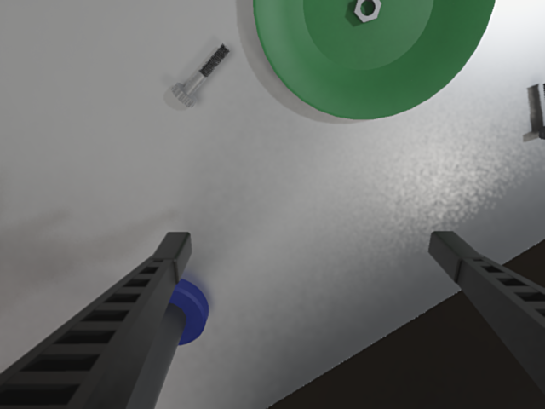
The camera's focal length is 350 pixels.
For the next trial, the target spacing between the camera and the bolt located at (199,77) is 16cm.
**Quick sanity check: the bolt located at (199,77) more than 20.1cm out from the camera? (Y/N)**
Y

